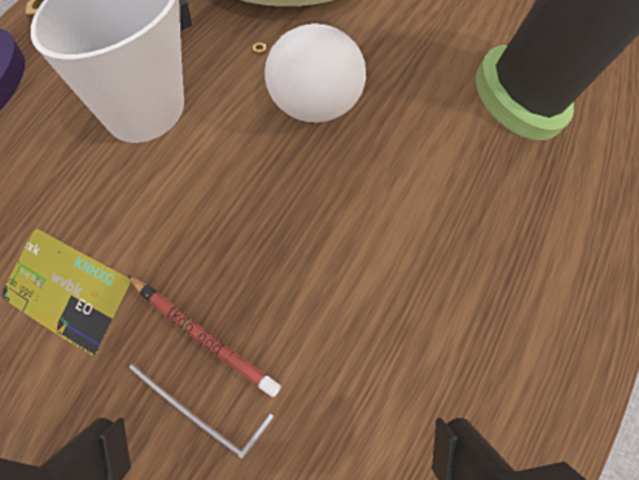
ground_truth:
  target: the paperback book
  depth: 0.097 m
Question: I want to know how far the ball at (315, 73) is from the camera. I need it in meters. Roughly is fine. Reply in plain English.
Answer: The depth of the ball at (315, 73) is 0.24 m.

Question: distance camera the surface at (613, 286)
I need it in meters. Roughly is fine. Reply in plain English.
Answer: The z-distance from the camera to the surface at (613, 286) is 0.28 m.

